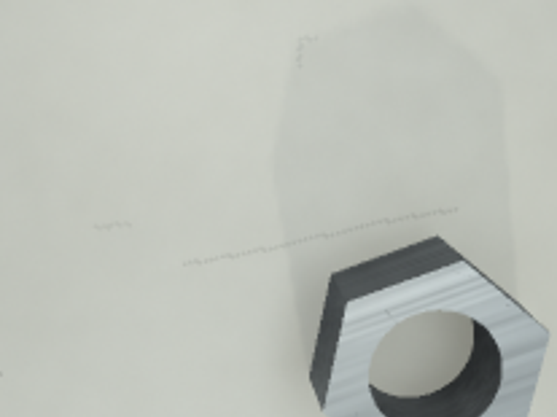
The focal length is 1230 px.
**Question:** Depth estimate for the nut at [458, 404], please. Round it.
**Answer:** 16 centimetres

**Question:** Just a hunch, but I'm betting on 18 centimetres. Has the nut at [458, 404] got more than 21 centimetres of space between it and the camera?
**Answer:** No

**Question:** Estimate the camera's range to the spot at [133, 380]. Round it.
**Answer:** 17 centimetres

